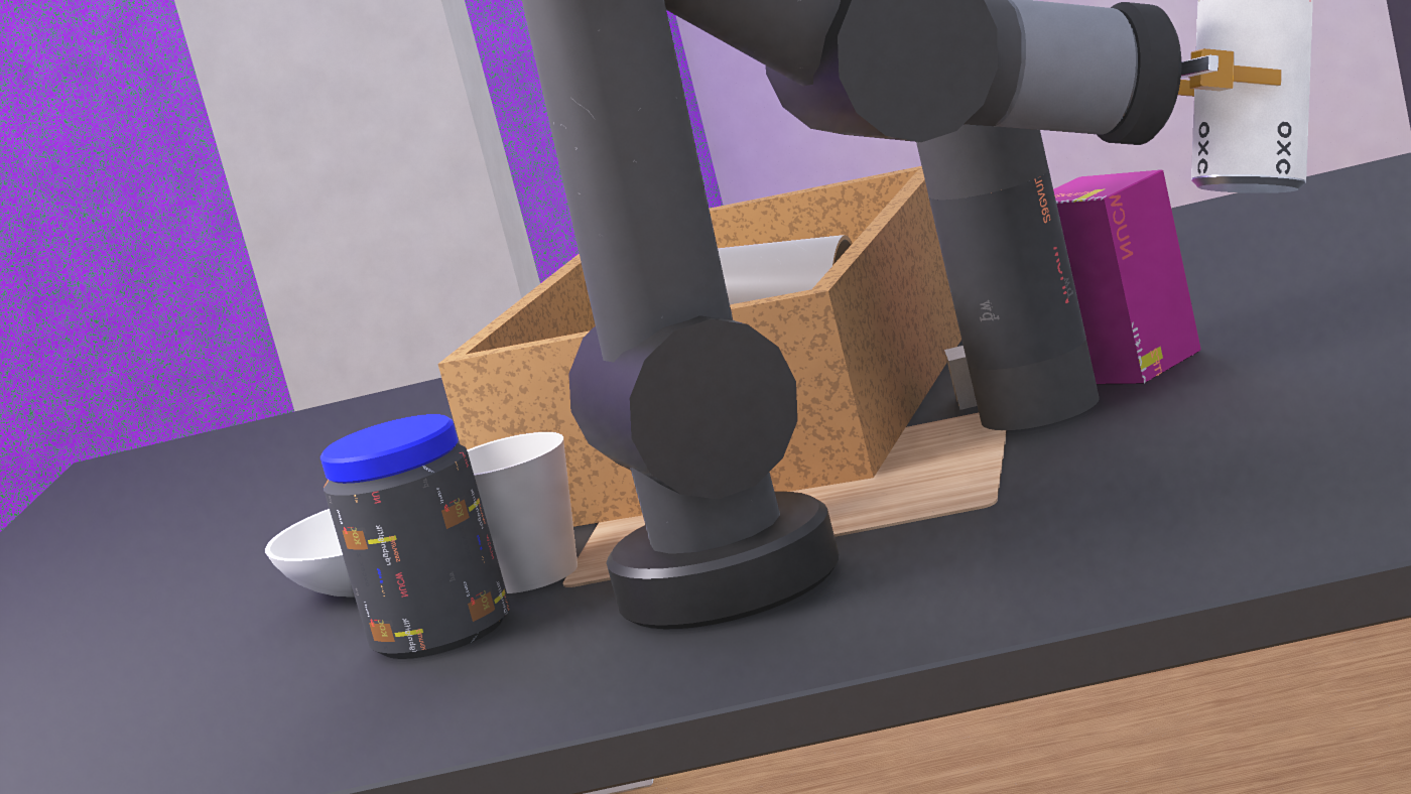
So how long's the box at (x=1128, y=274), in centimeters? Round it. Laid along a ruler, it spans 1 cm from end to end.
Roughly 13 cm. The 1 cm figure must have the wrong number or unit.
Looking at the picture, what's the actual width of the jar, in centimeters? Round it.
roughly 8 cm
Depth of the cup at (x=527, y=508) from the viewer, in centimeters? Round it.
roughly 156 cm
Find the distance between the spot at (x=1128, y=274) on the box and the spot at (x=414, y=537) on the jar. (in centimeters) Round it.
roughly 50 cm
